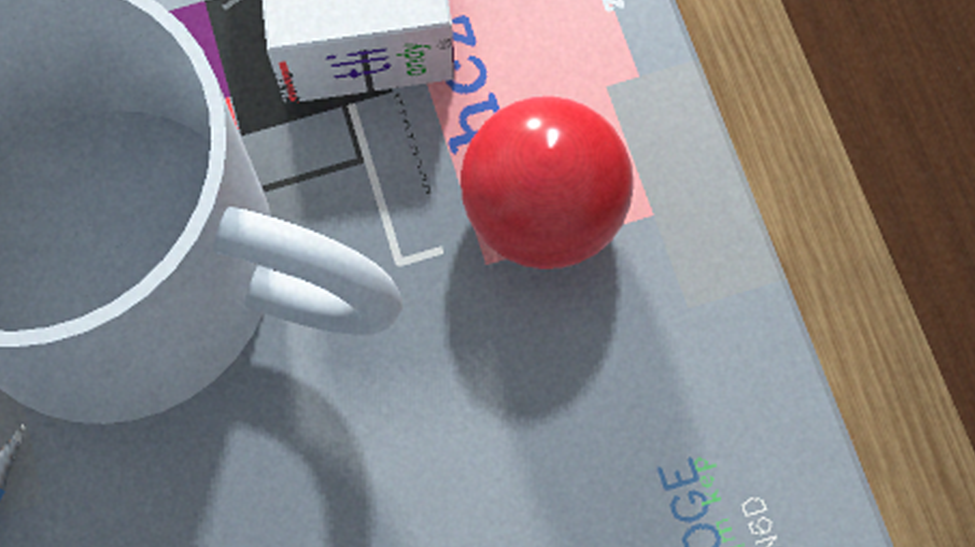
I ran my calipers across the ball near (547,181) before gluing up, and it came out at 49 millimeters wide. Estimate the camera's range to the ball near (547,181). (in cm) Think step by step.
Physical size ≈ 4.9 cm (given)
Endpoints: (461, 183), (633, 183)
Size in the image = 633 − 461 = 172 px
Focal length ≈ 1600 px
Depth = focal length × physical size ÷ size in the image = 1600 × 4.9 ÷ 172 = 45.6 cm
